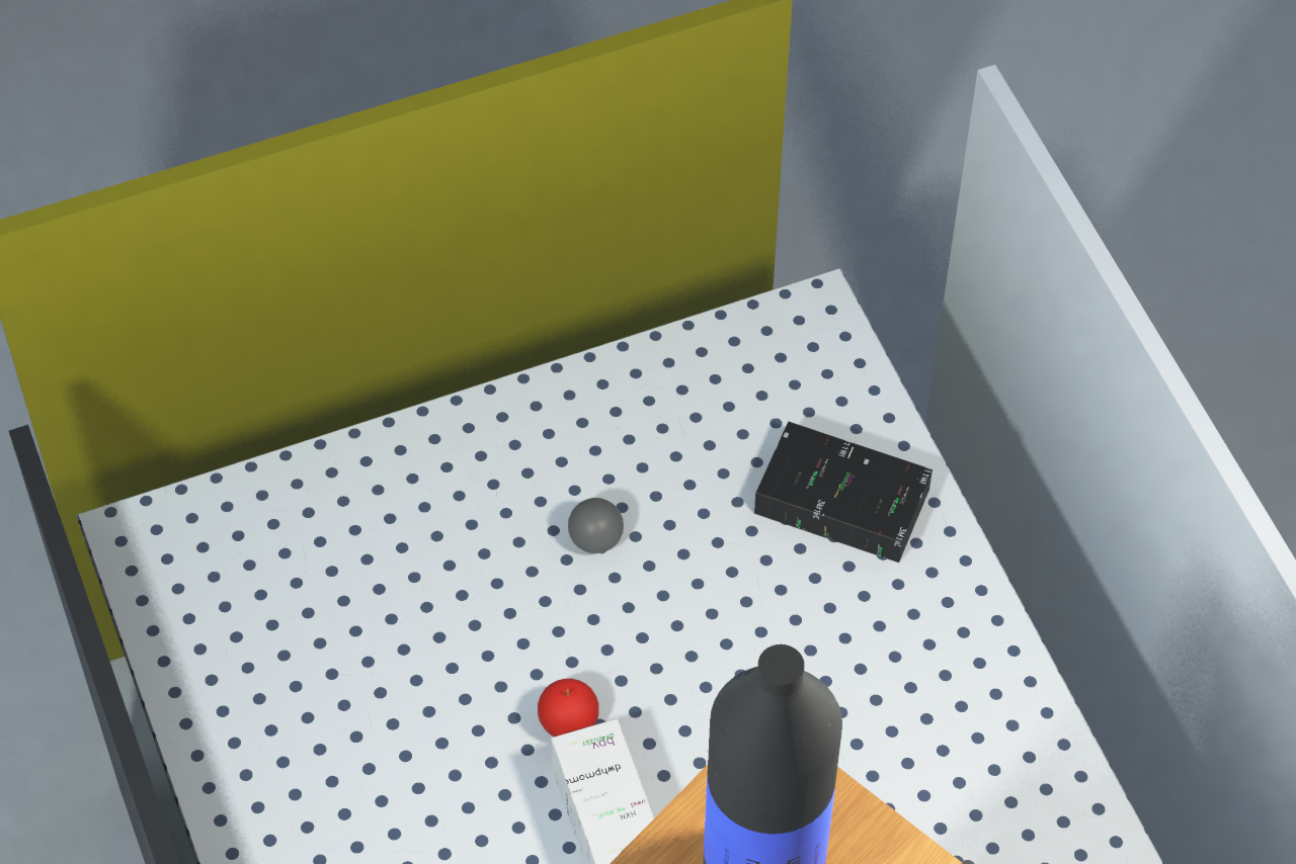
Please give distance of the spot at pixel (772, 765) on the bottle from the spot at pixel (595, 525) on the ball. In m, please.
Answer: approximately 1.07 metres
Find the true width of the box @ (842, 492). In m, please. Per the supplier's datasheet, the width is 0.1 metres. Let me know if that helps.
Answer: 0.1 metres
